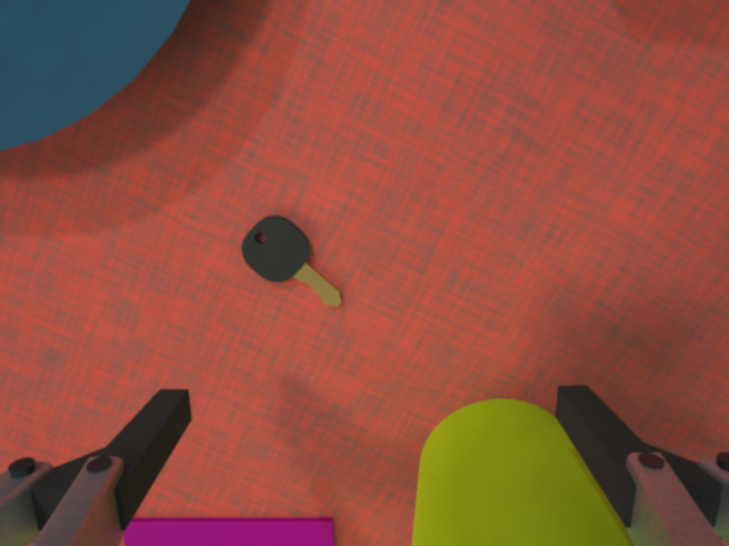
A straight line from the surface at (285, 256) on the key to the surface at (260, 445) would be 7.7 centimetres long.
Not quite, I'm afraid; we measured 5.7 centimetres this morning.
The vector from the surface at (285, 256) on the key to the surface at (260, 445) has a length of 5.7 centimetres.
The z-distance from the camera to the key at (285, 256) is 13.1 centimetres.
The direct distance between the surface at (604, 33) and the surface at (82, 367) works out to 15.4 centimetres.
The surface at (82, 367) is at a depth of 14.4 centimetres.
